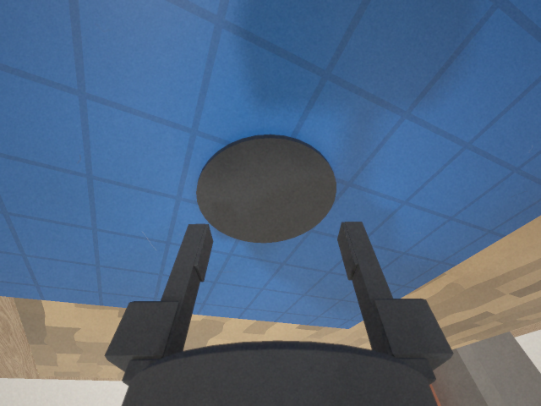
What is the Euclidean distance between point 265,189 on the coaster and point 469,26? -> 114 mm
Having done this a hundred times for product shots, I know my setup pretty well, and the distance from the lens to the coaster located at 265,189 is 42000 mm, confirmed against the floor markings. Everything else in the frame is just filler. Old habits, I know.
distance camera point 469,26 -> 96 mm
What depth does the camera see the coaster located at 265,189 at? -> That 42000 mm doesn't fit this picture. I'd estimate 142 mm.
